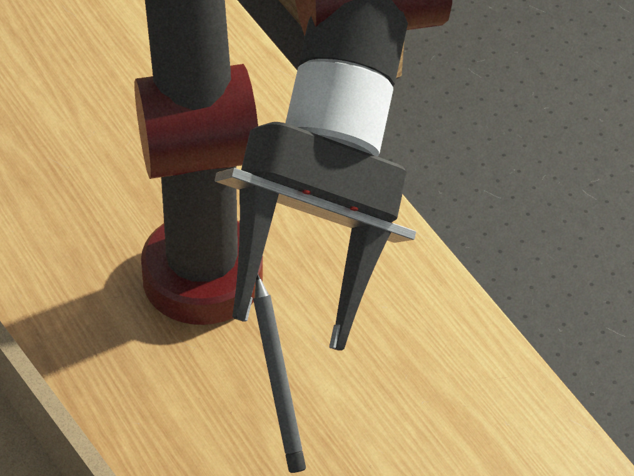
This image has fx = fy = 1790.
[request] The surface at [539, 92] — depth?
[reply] 261.9 centimeters
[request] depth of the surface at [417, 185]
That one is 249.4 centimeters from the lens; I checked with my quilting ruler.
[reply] 249.4 centimeters
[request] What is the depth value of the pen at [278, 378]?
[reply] 106.7 centimeters
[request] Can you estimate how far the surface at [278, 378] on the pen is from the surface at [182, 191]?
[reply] 40 centimeters
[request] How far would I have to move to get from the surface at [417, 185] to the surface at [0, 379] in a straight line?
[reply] 111.7 centimeters
